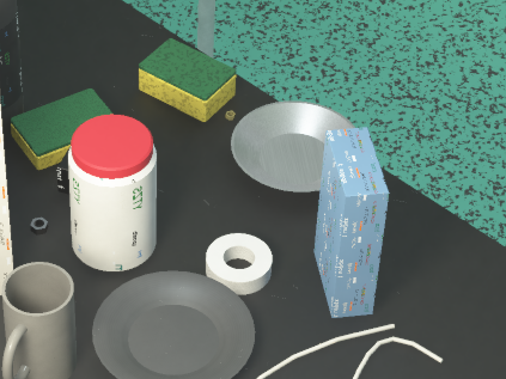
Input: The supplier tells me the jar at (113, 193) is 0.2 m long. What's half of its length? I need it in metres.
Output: 0.1 m
